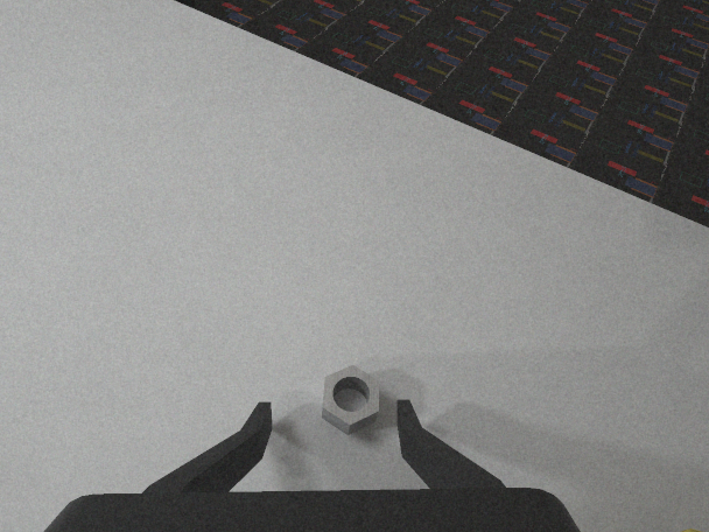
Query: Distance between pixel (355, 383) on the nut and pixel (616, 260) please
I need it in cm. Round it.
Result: 14
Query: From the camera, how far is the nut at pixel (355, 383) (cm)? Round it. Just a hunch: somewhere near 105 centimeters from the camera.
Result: 19
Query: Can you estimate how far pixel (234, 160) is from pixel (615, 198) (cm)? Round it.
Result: 19
